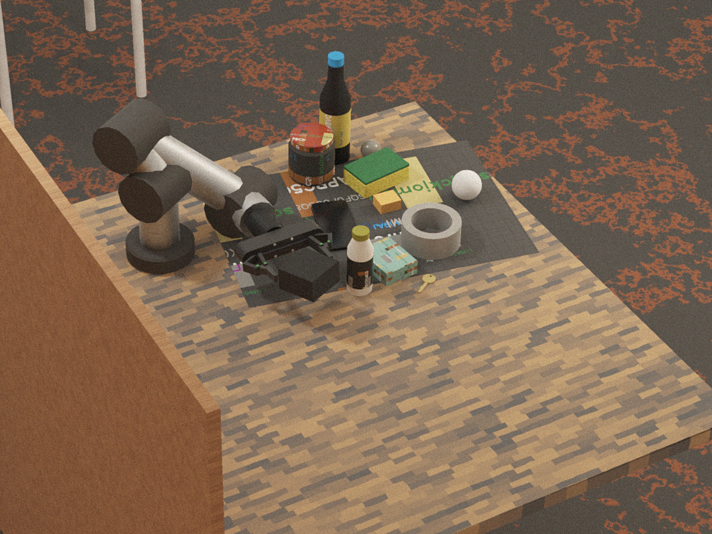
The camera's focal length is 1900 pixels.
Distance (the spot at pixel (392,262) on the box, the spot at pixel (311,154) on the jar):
0.31 m
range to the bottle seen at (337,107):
3.61 m
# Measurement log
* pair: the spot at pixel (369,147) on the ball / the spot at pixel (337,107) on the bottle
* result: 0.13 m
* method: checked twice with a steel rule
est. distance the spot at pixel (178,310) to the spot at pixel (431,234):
0.52 m
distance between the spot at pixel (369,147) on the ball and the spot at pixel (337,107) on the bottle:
0.13 m
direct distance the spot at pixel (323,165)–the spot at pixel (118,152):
0.51 m
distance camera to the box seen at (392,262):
3.7 m
